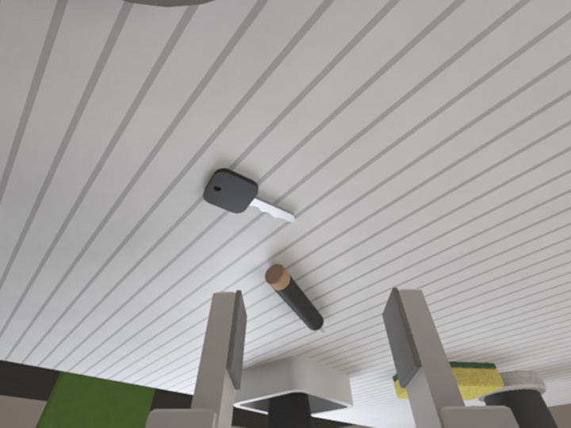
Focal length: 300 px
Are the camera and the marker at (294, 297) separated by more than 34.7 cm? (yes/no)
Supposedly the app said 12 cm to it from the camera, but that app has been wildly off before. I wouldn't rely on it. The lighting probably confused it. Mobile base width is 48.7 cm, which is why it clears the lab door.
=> No
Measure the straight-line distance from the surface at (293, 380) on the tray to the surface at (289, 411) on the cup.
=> 6.4 cm
